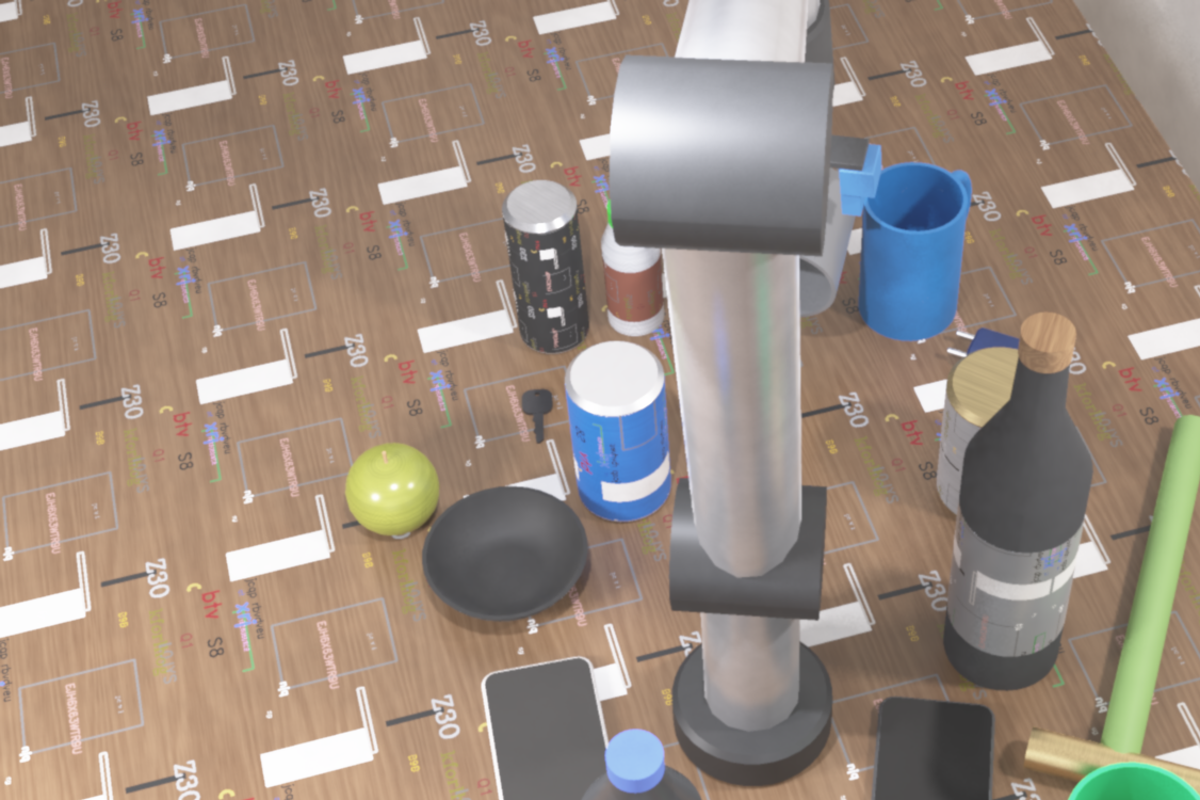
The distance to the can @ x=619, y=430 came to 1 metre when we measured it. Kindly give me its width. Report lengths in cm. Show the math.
Distance from the camera ≈ 100.0 cm (as stated)
Opposite edges: (571, 434), (666, 428)
Apparent size = √((666 − 571)² + (434 − 428)²) = 95 px
Focal length ≈ 2010 px
Physical size = distance from the camera × apparent size ÷ focal length = 100.0 × 95 ÷ 2010 = 4.7 cm
